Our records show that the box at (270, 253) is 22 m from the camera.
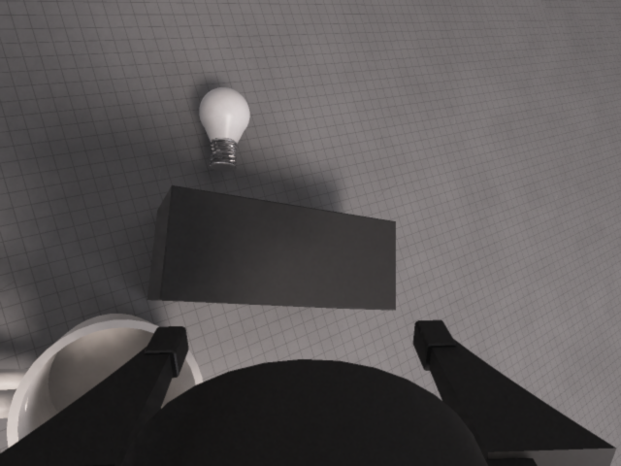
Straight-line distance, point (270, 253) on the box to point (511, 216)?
29.2 cm.
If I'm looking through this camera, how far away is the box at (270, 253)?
22 m can't be right. It looks like about 21.6 cm.
